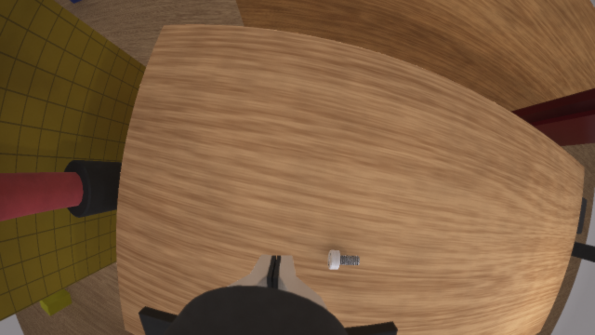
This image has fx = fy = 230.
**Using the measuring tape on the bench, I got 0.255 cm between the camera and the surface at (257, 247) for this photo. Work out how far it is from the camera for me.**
0.255 cm can't be right. It looks like about 0.255 metres.

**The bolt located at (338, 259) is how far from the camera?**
0.235 metres.

